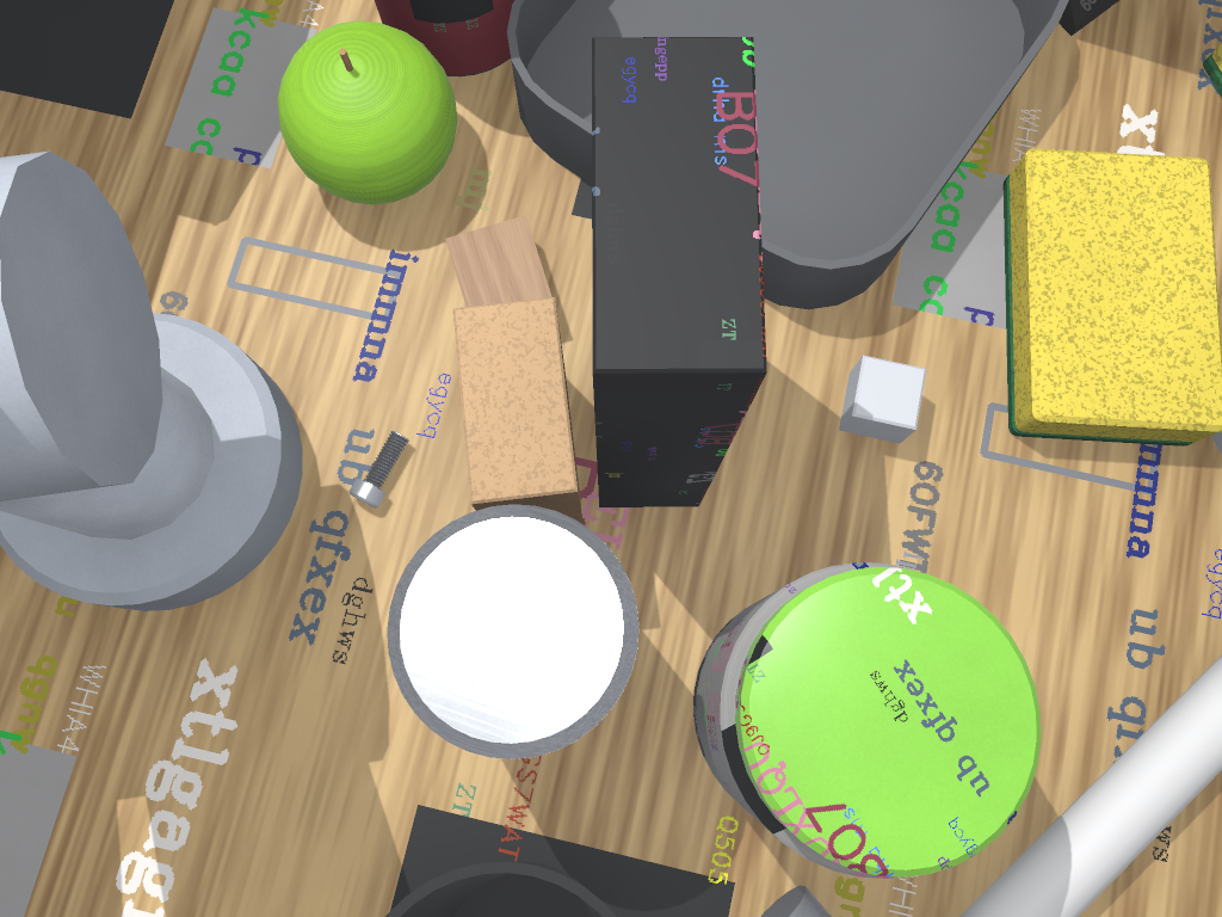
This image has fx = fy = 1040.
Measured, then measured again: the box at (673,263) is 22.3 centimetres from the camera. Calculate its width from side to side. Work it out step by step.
Distance = 22.3 cm (from the question)
Endpoints: (592, 273), (762, 270)
Span in pixels = √((762 - 592)² + (273 - 270)²) = 170 px
Actual span = distance · span in pixels / focal length = 22.3 · 170 / 1040 = 3.6 cm
